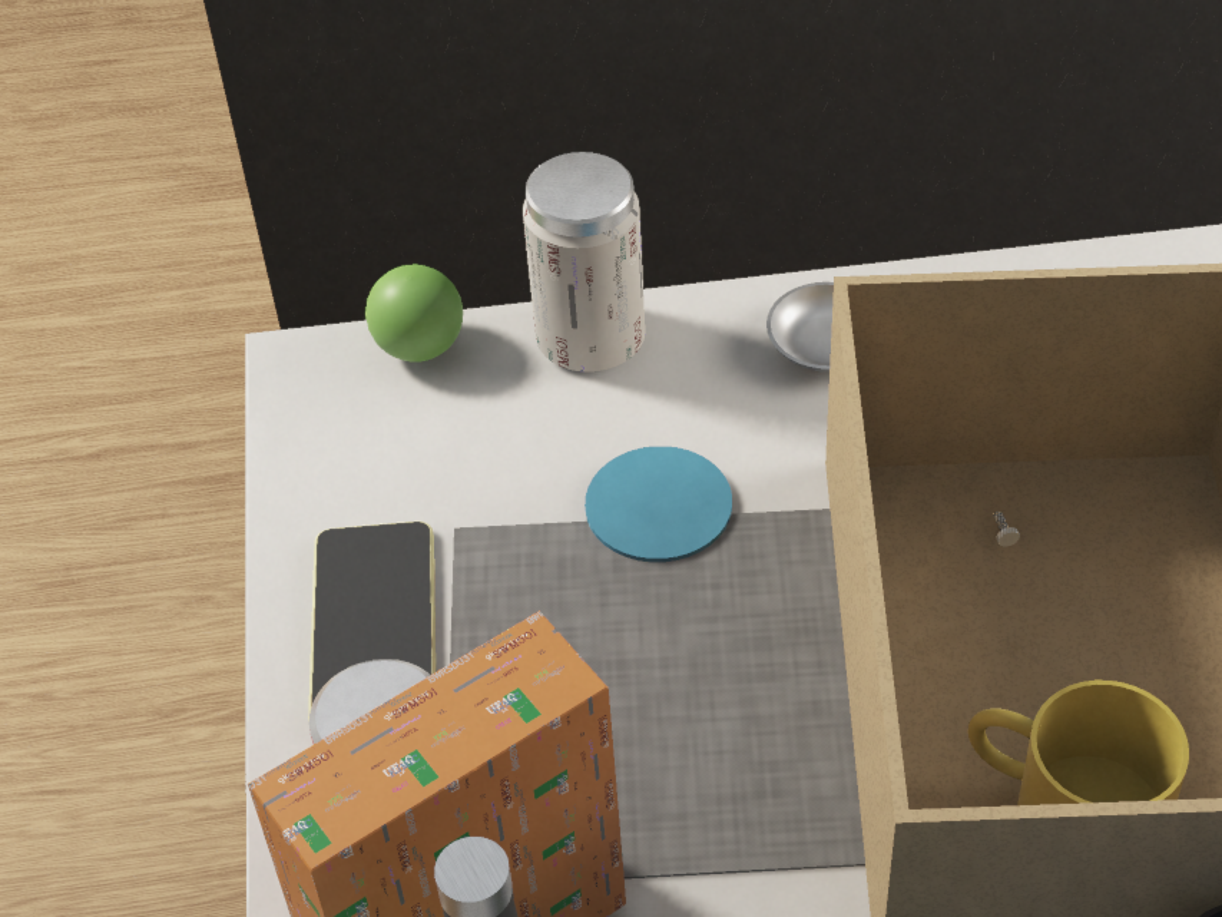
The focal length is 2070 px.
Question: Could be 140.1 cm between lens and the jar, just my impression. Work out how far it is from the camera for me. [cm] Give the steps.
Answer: Real size ≈ 15.2 cm
Edge pixels: (575, 152), (596, 370)
Size in the image = √((596 - 575)² + (370 - 152)²) = 219 px
Depth = focal length × real size / size in the image = 2070 × 15.2 / 219 = 143.7 cm
